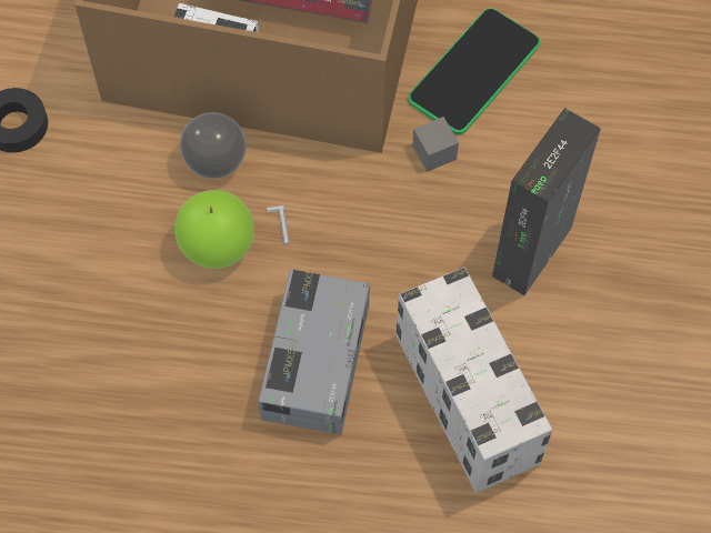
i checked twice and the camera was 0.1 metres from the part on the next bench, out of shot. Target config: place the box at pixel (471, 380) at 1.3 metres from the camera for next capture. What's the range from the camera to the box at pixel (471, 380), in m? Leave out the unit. 1.32
